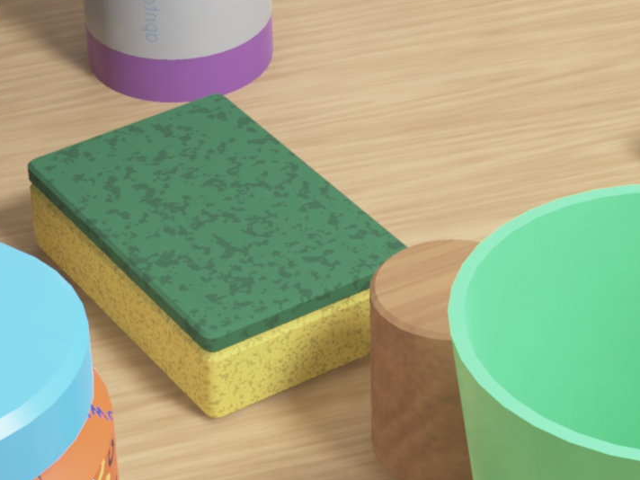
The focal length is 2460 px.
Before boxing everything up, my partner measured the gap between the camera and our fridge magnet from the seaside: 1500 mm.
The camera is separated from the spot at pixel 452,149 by 708 mm.
